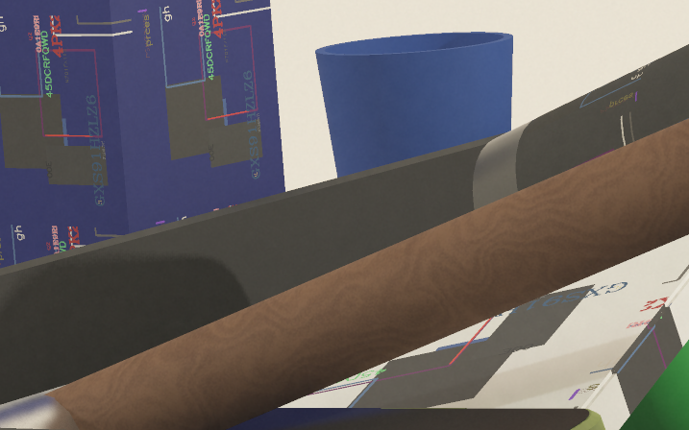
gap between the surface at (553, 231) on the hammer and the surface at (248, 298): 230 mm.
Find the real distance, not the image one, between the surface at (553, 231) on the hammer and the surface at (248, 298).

It comes to 230 mm.

